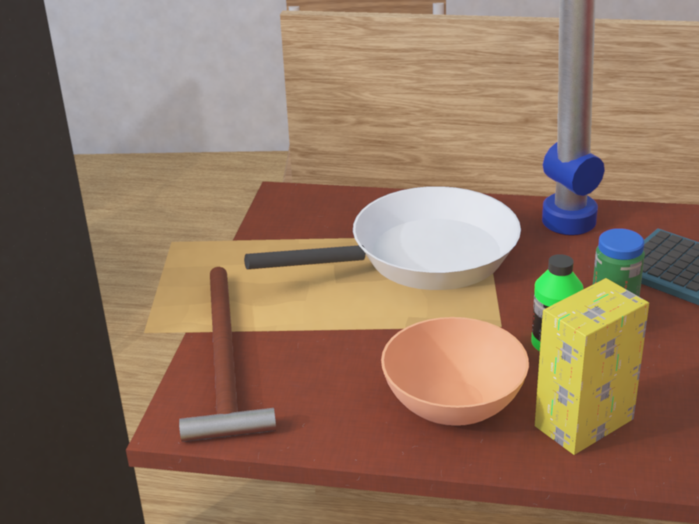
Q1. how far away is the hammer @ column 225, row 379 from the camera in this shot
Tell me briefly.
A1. Close to 1.328 m.

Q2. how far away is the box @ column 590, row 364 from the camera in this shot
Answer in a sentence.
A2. The depth is 1.17 m.

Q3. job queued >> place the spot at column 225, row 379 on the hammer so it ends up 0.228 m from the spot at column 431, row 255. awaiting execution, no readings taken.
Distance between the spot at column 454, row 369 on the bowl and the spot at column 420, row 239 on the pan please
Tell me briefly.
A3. Around 0.321 m.

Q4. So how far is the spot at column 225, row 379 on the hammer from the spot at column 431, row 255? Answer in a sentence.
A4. It's about 0.404 m.

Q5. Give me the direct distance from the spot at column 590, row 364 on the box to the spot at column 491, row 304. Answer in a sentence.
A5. That's roughly 0.326 m.

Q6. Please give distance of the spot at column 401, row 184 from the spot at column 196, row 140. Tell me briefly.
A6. Somewhere around 2.078 m.

